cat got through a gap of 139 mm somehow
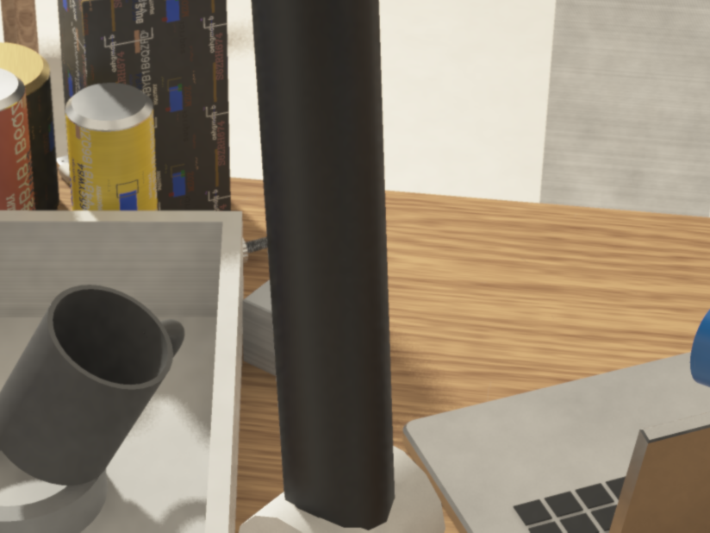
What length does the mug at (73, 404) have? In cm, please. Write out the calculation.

Distance from the camera ≈ 109.5 cm
Endpoints: (30, 475), (132, 297)
Apparent size = sqrt((132 - 30)^2 + (475 - 297)^2) = 205 px
Focal length ≈ 2040 px
Physical size = distance from the camera * apparent size / focal length = 109.5 * 205 / 2040 = 11.0 cm
